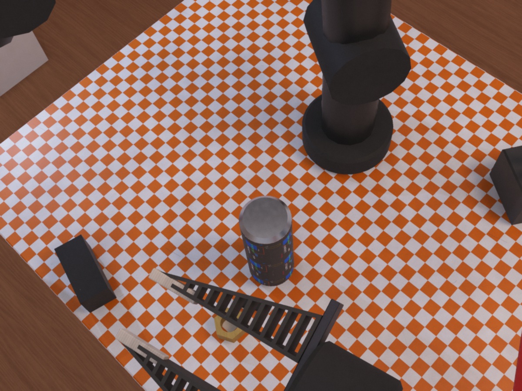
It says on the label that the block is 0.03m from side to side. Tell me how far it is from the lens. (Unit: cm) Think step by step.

Physical size ≈ 3.0 cm (from the question)
Endpoints: (69, 281), (100, 266)
Size in the image = √((100 - 69)² + (281 - 266)²) = 34 px
Focal length ≈ 630 px
Depth = focal length × physical size / size in the image = 630 × 3.0 / 34 = 55.6 cm
